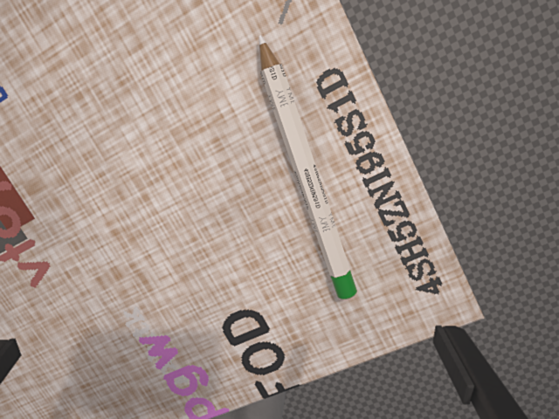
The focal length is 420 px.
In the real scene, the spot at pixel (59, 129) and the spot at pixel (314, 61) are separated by 13.2 centimeters, point to point.
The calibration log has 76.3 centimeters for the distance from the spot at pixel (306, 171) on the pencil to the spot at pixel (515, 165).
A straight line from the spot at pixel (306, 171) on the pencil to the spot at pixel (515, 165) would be 76.3 centimeters long.
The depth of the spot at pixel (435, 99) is 79 centimeters.
